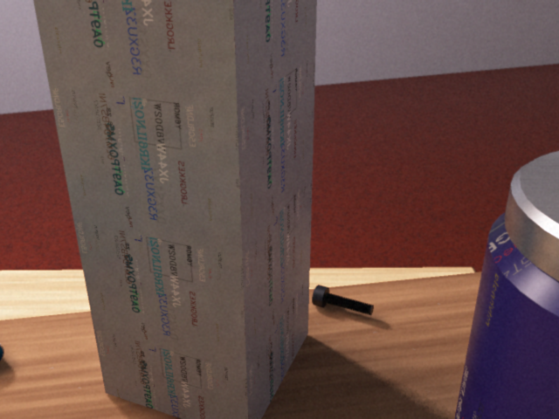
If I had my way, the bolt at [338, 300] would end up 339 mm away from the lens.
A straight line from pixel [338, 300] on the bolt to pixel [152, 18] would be 190 mm long.
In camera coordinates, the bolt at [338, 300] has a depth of 321 mm.
